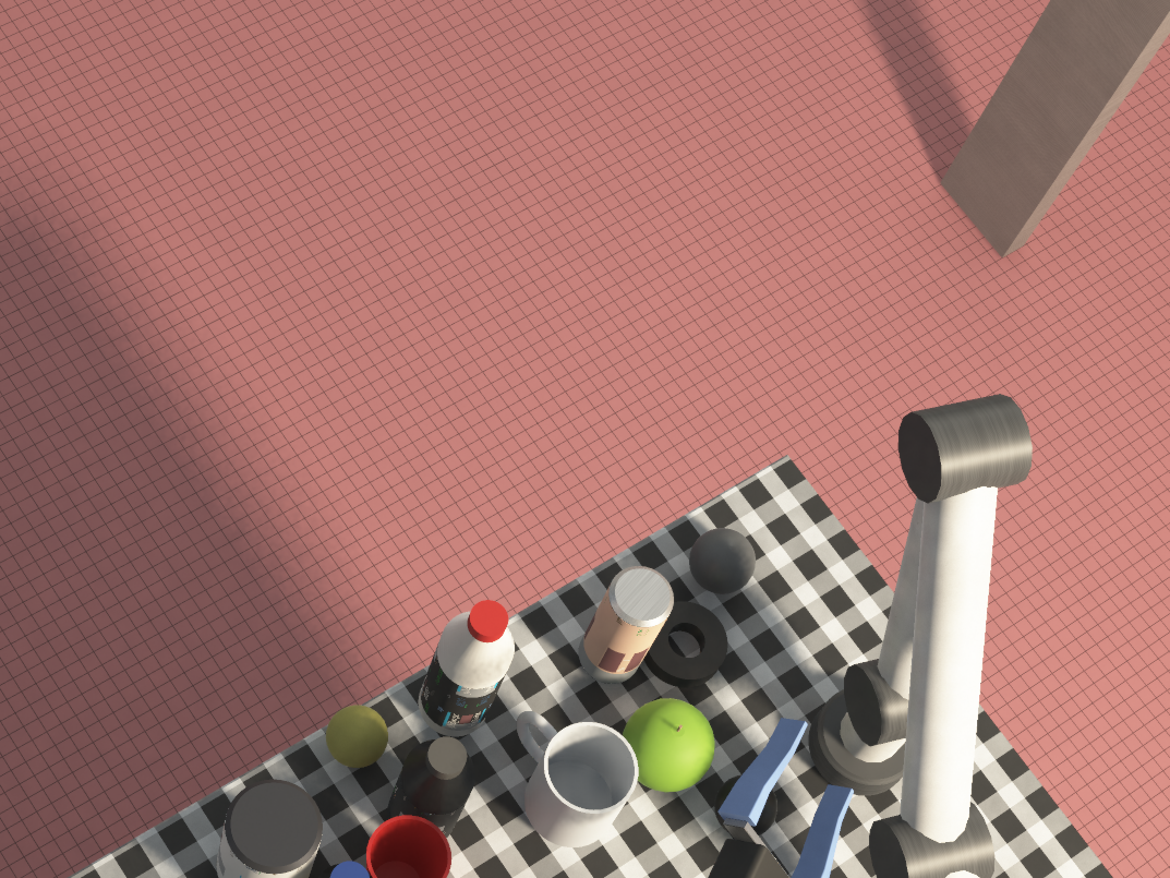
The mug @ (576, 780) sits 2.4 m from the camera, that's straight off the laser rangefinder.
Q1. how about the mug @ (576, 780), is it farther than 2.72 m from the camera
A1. No

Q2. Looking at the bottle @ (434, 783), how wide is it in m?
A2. 0.07 m

